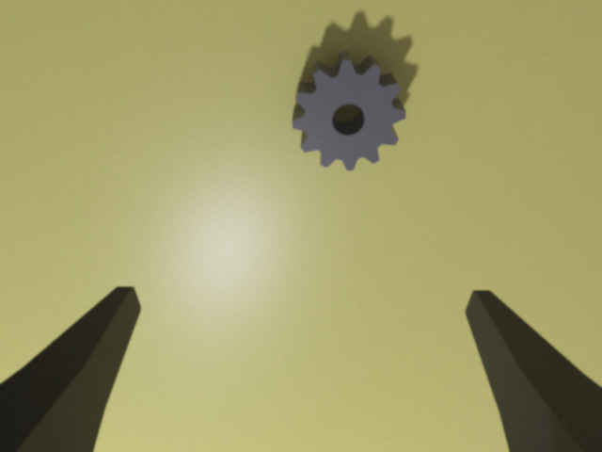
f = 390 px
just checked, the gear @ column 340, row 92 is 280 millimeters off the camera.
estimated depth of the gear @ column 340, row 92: 280 millimeters
